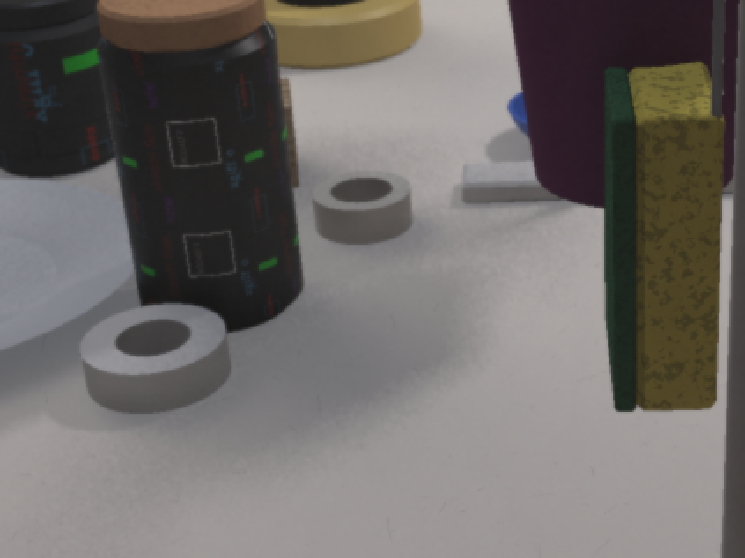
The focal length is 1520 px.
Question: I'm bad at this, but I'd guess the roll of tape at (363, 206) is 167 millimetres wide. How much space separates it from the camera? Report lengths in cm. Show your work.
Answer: Actual size ≈ 5.0 cm
Endpoints: (313, 211), (411, 203)
Size in pixels = sqrt((411 - 313)^2 + (211 - 203)^2) = 98 px
Distance from the camera = focal length * actual size / size in pixels = 1520 * 5.0 / 98 = 77.6 cm
